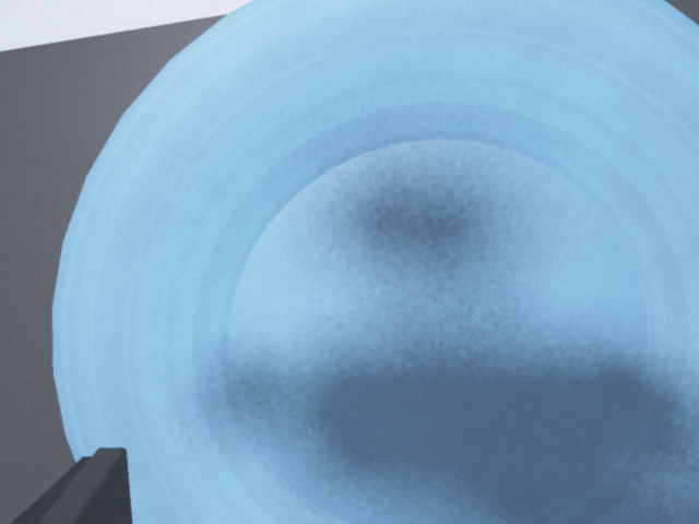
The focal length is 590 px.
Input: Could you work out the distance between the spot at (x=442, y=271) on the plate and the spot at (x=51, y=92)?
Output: 5.7 inches
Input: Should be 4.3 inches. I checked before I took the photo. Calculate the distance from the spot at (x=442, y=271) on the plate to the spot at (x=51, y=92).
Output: 4.3 inches
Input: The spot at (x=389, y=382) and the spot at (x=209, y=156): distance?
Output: 2.9 inches
